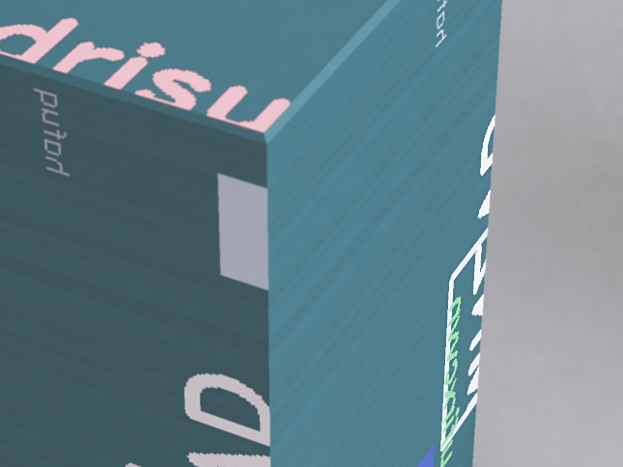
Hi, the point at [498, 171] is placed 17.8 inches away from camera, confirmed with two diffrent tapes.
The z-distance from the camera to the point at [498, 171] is 17.8 inches.
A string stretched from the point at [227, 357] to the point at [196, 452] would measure 0.7 inches.
